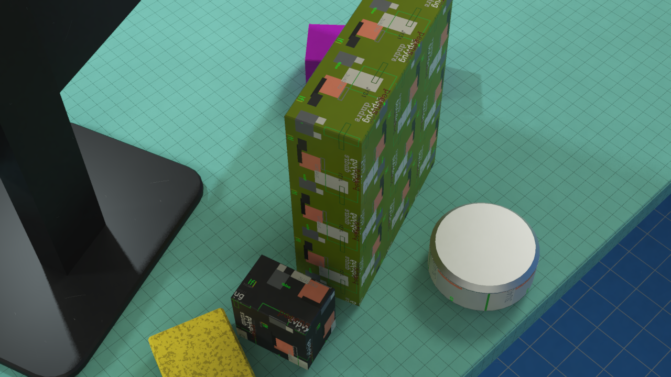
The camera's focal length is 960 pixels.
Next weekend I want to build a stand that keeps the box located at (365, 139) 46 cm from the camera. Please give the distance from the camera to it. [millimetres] 594
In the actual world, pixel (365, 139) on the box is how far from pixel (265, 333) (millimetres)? 189
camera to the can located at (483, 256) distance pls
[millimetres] 732
